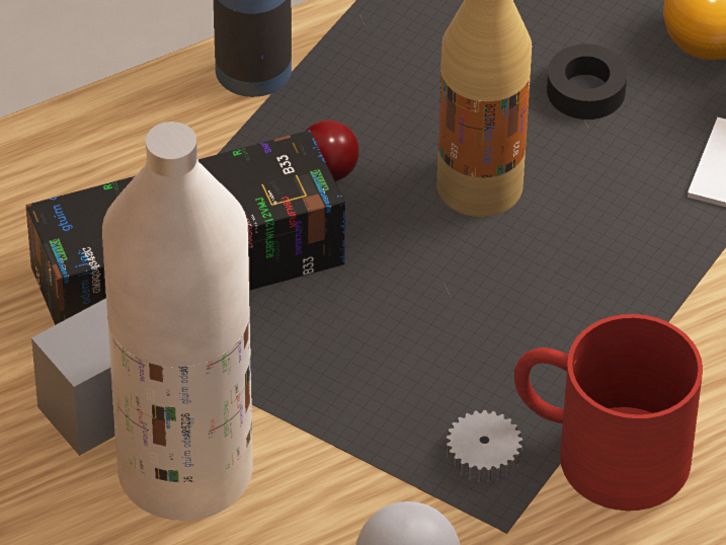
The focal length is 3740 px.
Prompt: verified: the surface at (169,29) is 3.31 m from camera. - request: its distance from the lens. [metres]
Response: 3.31

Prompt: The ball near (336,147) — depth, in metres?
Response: 2.22

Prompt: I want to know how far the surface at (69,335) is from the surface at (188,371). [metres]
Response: 0.13

